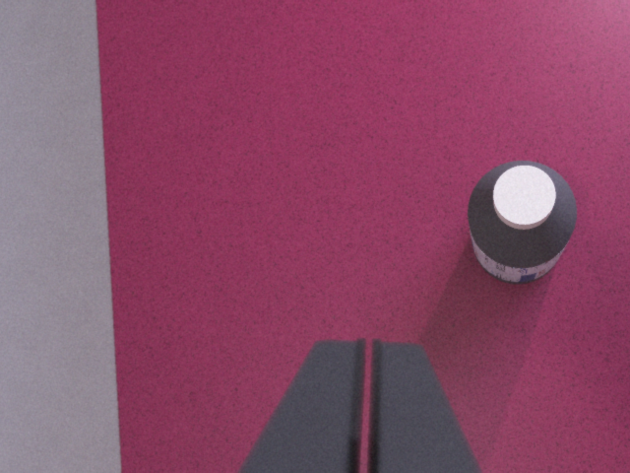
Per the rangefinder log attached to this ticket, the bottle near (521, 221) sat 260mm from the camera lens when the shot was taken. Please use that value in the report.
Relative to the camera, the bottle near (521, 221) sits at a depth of 260mm.
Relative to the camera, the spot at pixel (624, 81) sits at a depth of 357mm.
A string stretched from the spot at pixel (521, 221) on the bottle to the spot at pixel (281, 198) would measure 162mm.
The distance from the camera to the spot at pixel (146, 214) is 409mm.
